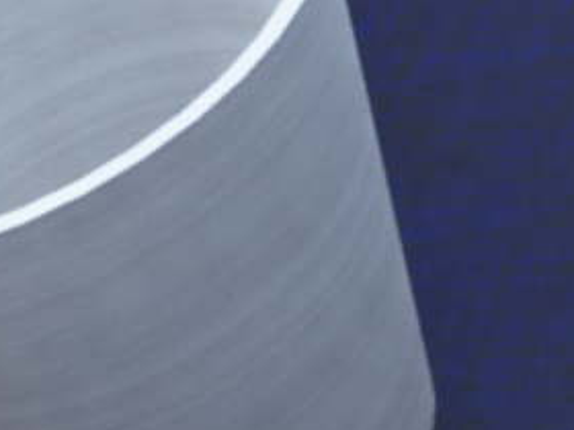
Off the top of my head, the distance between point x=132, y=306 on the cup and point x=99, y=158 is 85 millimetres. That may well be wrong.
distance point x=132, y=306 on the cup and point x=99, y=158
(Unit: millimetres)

About 78 millimetres.

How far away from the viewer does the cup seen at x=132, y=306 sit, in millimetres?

About 277 millimetres.

